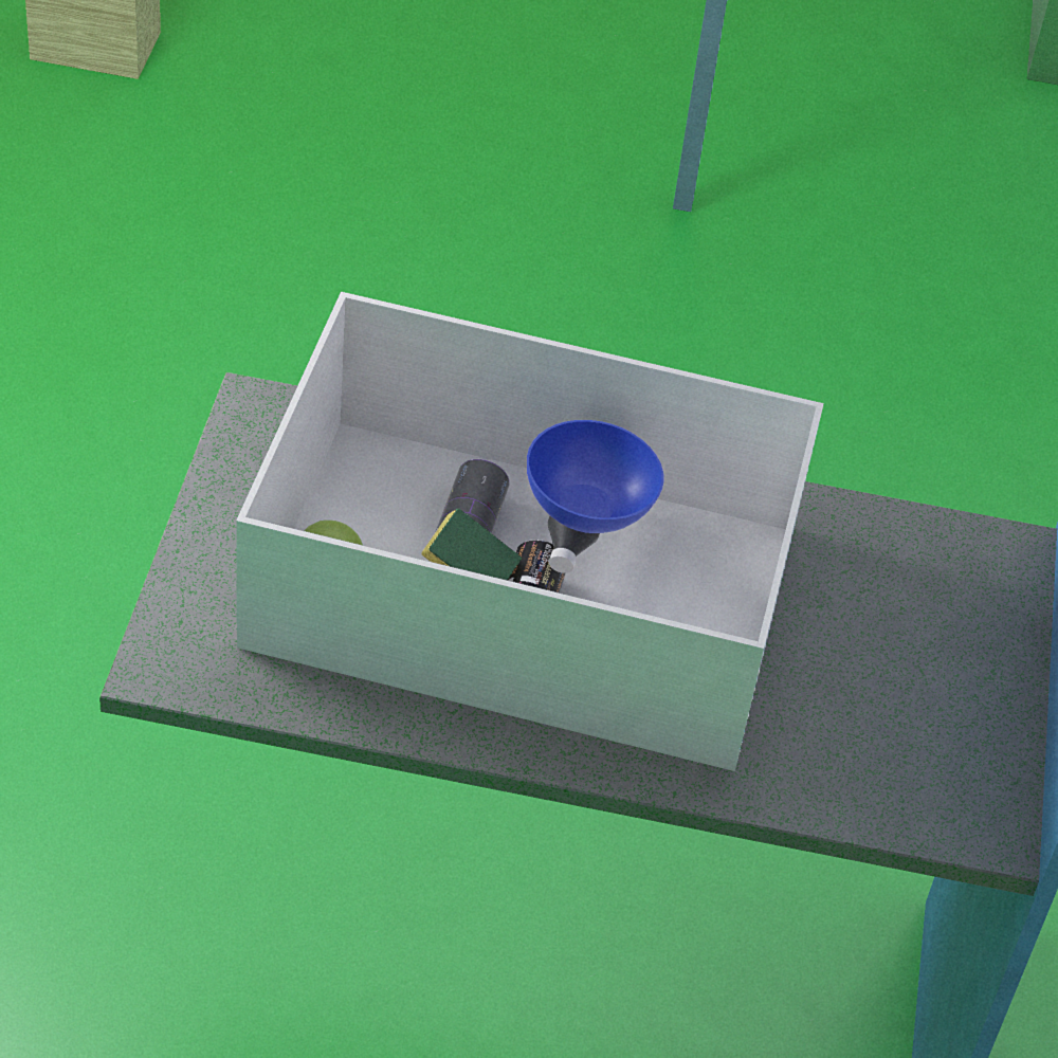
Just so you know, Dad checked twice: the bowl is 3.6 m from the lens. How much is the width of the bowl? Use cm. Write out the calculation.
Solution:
Depth = 360.0 cm (from the question)
Endpoints: (528, 476), (662, 476)
Span in pixels = 662 - 528 = 134 px
Focal length ≈ 2530 px
True span = depth · span in pixels / focal length = 360.0 · 134 / 2530 = 19.1 cm
